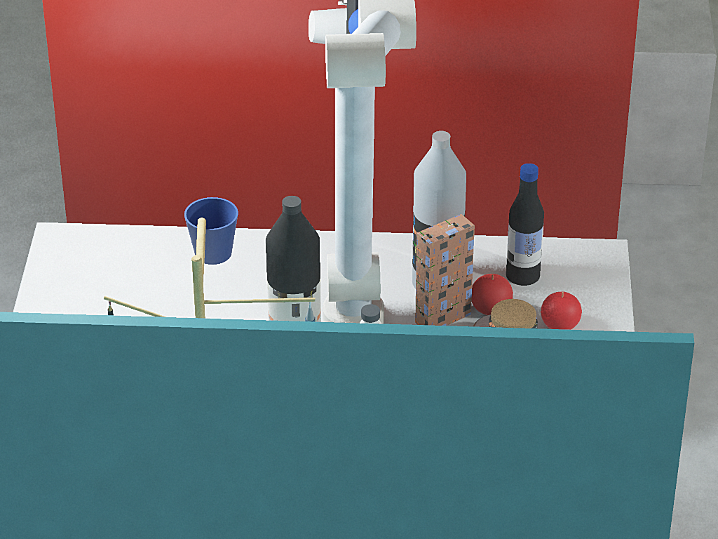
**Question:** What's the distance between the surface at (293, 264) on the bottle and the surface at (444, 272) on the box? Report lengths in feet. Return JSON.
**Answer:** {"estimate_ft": 0.9}

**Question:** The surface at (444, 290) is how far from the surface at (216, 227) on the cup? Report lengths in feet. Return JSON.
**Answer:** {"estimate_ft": 1.3}

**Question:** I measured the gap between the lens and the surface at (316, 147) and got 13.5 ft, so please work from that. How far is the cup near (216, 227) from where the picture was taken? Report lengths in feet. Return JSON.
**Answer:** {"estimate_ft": 11.4}

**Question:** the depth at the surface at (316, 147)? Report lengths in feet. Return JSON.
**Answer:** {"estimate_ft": 13.5}

